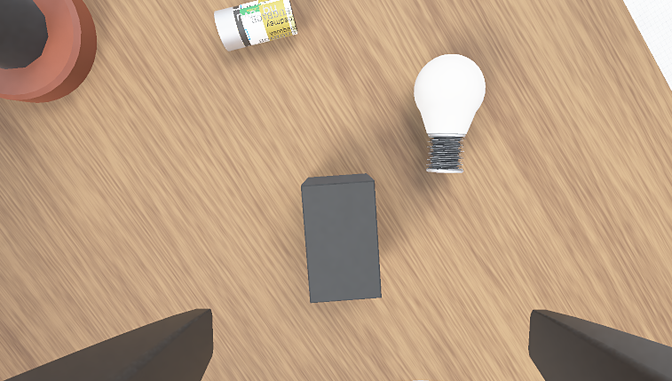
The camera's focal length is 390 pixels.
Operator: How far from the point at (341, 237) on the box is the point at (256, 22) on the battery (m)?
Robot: 0.149 m
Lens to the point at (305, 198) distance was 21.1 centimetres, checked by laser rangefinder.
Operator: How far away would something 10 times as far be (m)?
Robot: 2.11 m
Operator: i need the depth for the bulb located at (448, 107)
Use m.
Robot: 0.224 m
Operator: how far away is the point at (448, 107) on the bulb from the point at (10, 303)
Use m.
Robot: 0.326 m
